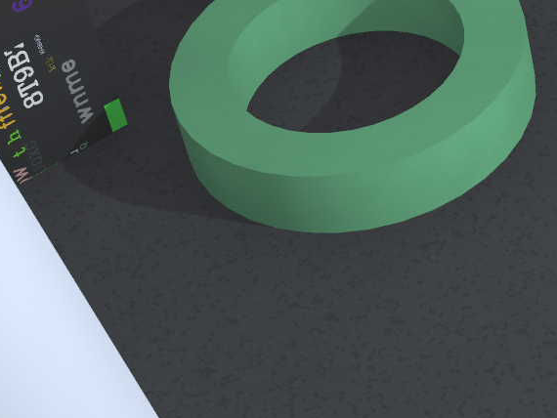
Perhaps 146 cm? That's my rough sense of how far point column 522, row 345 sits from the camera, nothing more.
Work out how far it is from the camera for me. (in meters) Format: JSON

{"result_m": 0.636}

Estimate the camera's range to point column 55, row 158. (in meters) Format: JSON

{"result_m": 0.733}

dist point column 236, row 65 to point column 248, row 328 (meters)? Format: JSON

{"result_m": 0.103}

